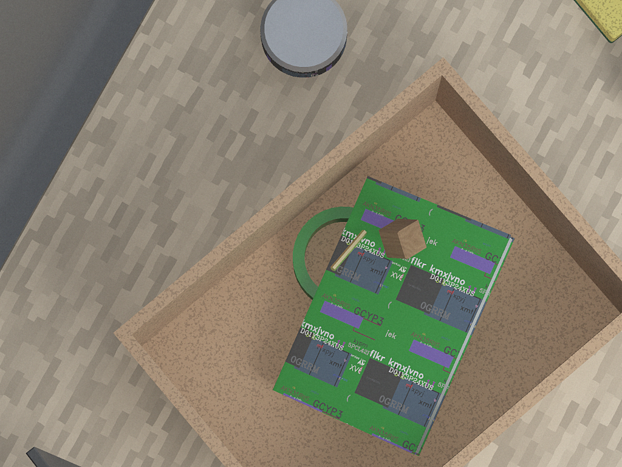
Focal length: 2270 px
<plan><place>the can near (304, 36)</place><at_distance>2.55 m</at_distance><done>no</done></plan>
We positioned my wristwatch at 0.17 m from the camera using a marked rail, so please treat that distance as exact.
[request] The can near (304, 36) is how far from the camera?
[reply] 2.21 m
